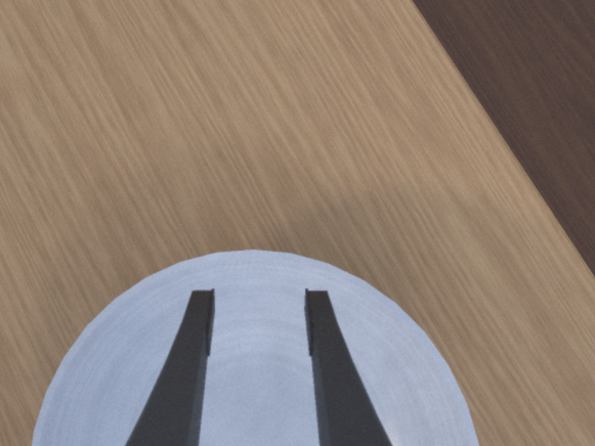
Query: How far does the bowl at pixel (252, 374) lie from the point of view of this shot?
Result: 258 mm
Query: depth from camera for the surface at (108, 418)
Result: 245 mm
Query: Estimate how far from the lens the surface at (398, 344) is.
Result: 233 mm
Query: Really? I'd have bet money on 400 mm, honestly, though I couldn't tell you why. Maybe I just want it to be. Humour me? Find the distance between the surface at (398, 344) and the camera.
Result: 233 mm
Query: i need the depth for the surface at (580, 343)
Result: 260 mm
